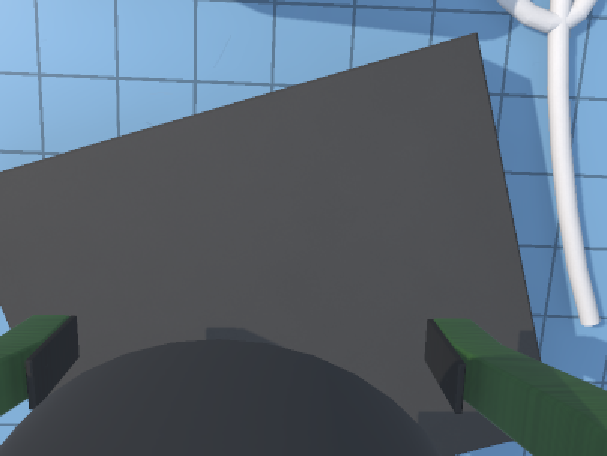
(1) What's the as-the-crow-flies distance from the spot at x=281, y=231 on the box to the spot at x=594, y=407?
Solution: approx. 10.8 cm
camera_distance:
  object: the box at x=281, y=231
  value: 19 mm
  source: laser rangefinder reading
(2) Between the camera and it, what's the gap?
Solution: I think there's been a mix-up: it looks like 19.2 cm, not 19 mm.
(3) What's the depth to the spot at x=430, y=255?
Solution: approx. 19.5 cm
